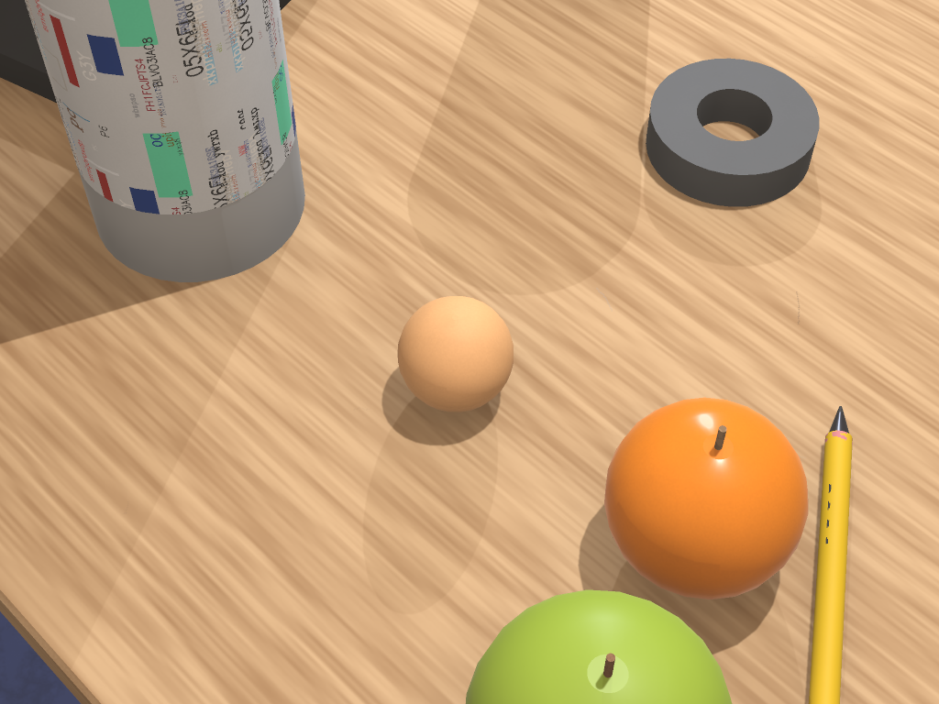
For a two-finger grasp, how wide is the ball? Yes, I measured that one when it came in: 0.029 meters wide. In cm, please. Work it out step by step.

True span = 2.9 cm (from the question)
So the width is 2.9 cm.
